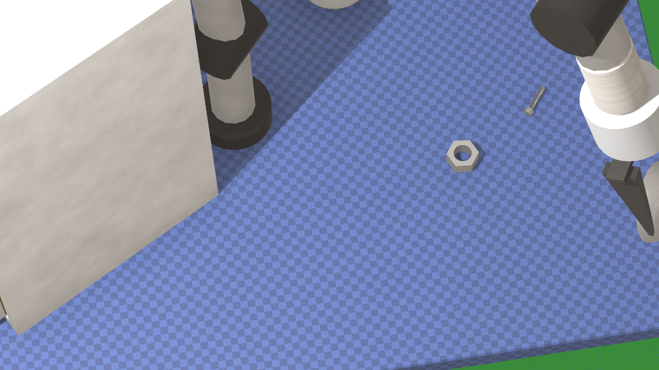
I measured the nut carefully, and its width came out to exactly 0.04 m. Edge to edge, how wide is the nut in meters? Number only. 0.04
